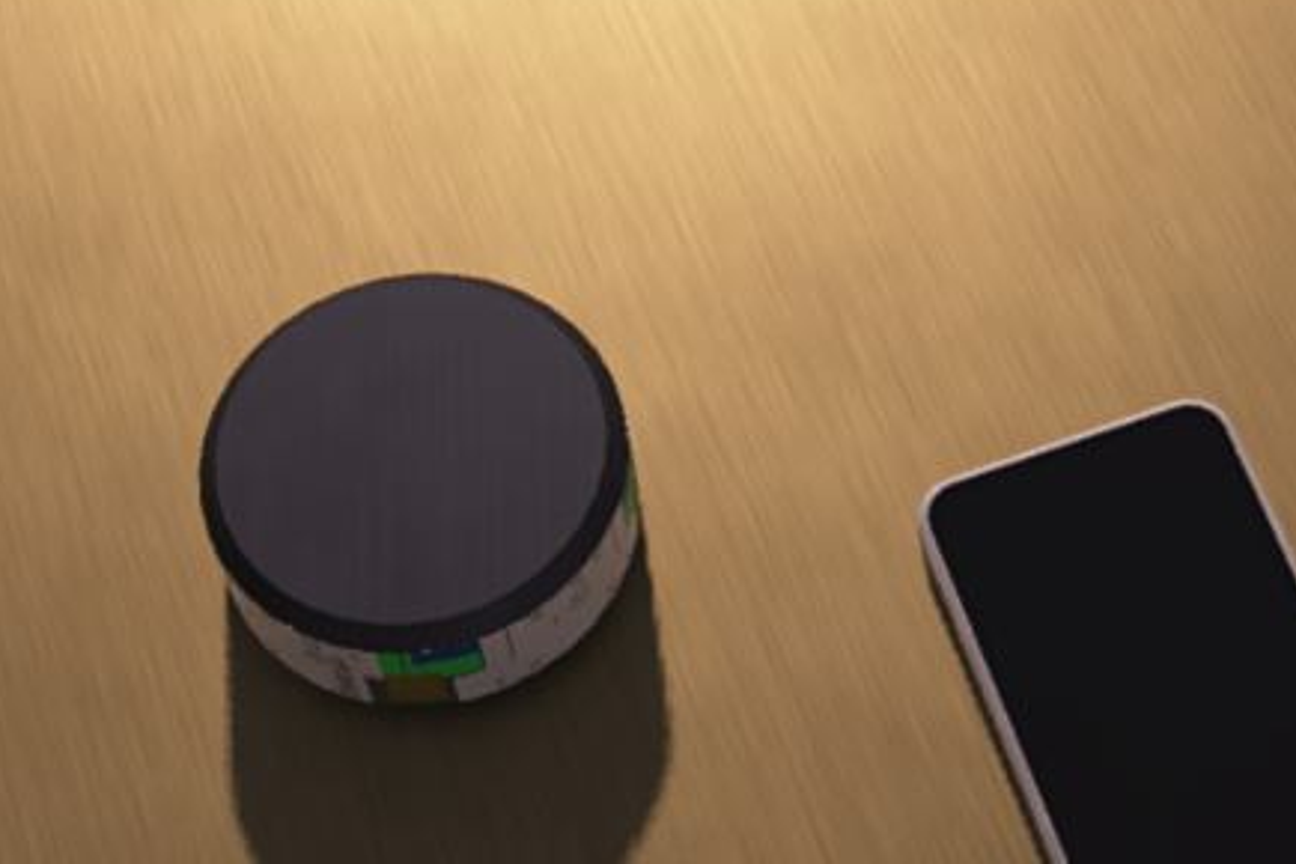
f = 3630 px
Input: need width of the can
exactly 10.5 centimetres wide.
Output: 10.5 centimetres
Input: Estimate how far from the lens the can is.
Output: 90.8 centimetres
